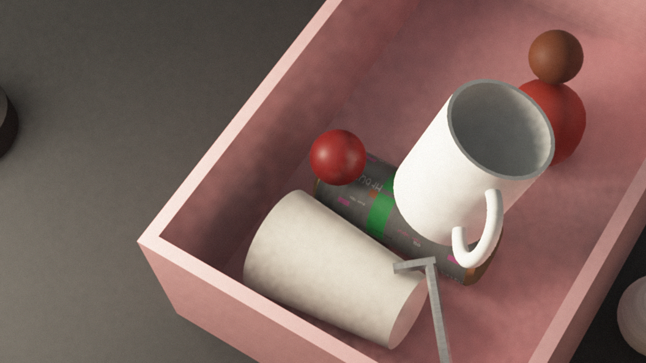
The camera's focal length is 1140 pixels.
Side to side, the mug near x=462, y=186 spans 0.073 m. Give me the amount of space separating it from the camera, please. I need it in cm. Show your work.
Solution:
Real span ~ 7.3 cm (given)
Edges: (426, 130), (518, 197)
Span in the image = sqrt((518 - 426)**2 + (197 - 130)**2) = 114 px
Distance = focal length * real span / span in the image = 1140 * 7.3 / 114 = 73.0 cm
